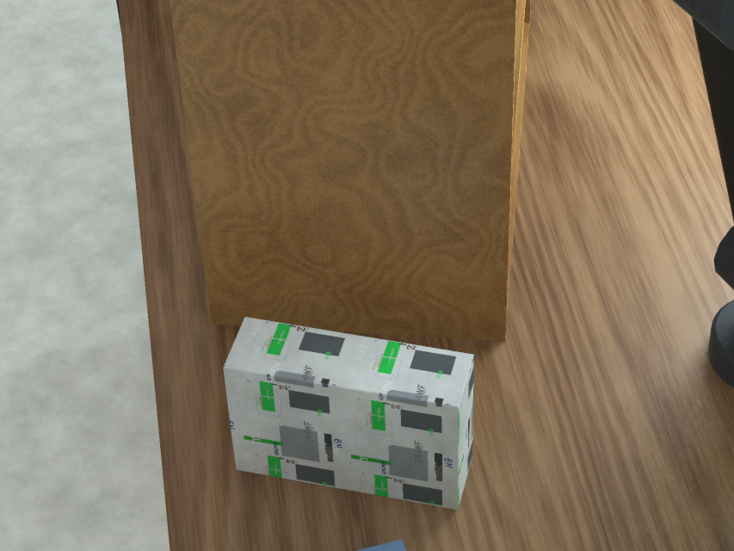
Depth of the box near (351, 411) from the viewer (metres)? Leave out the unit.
1.42

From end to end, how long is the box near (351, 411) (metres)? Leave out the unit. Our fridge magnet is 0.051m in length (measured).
0.2

